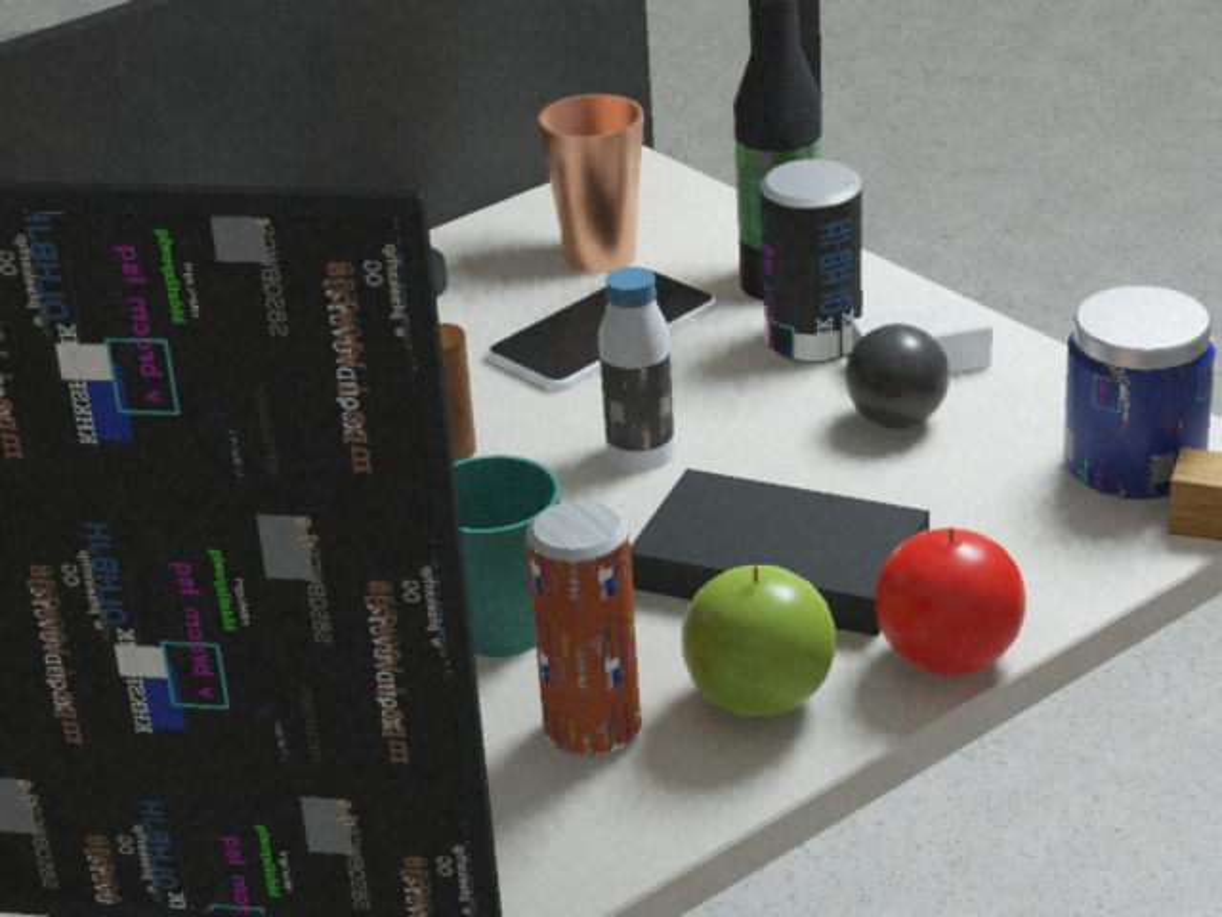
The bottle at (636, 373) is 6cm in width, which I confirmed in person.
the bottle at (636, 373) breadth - 6cm
